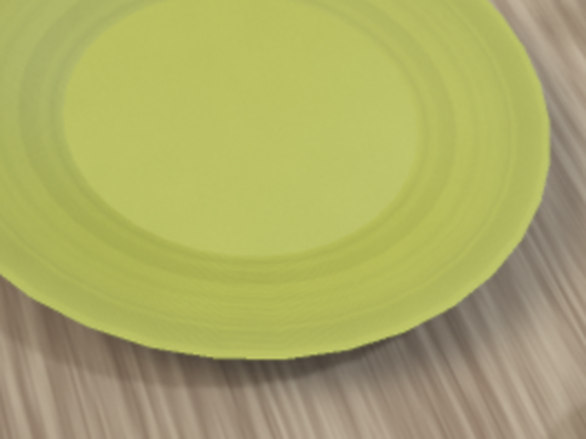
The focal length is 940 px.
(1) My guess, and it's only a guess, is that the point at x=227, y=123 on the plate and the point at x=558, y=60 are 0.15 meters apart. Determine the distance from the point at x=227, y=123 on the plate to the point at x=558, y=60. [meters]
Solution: That's roughly 0.169 meters.
